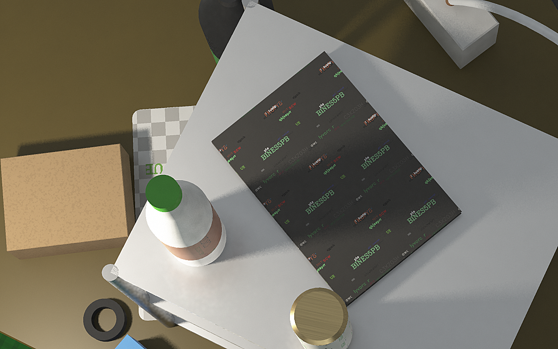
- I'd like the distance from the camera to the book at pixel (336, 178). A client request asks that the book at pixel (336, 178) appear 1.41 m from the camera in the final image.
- 1.57 m
